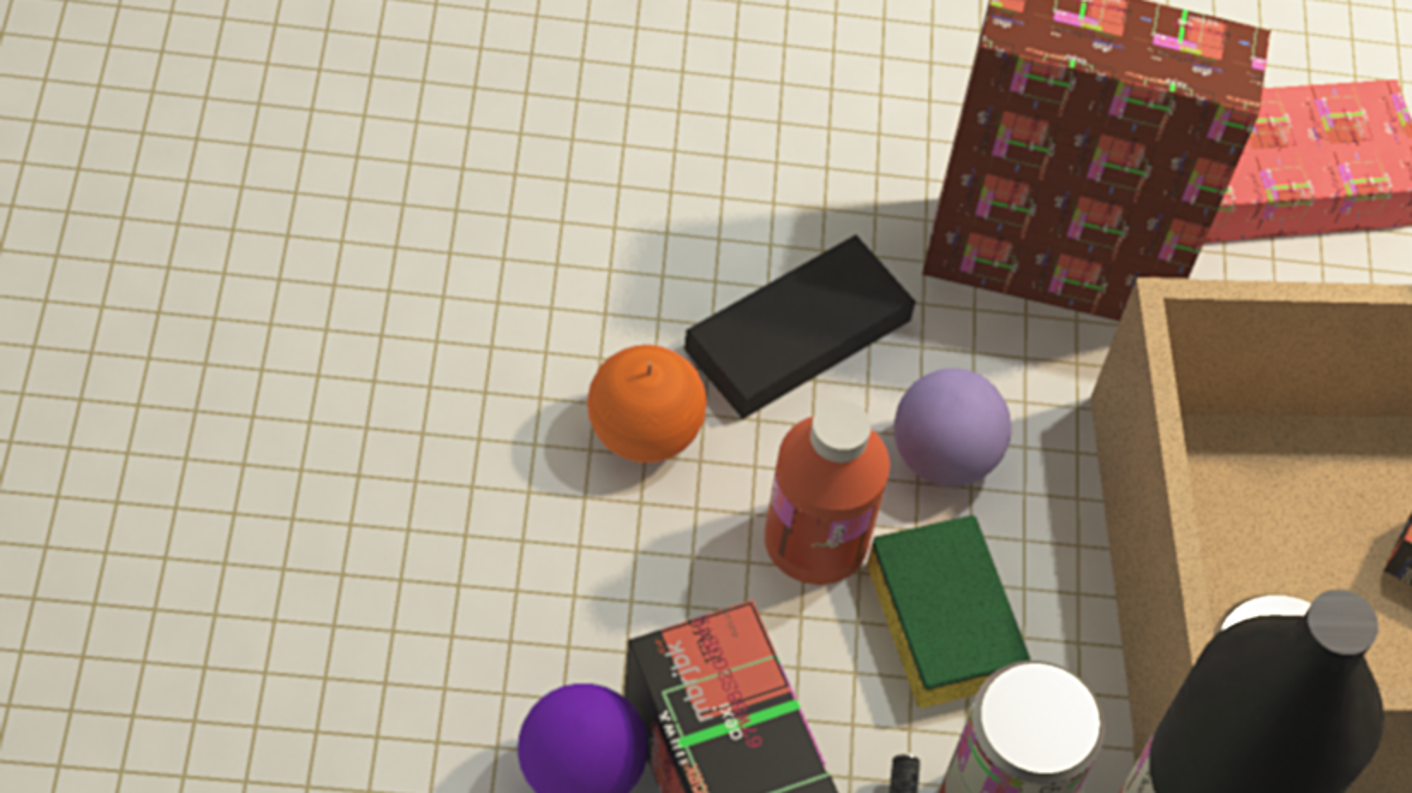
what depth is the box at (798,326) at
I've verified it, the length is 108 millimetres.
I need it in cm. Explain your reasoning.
Real size ~ 10.8 cm (given)
Edges: (708, 378), (889, 272)
Size in pixels = sqrt((889 - 708)**2 + (378 - 272)**2) = 210 px
Focal length ~ 2270 px
Depth = focal length * real size / size in pixels = 2270 * 10.8 / 210 = 116.7 cm
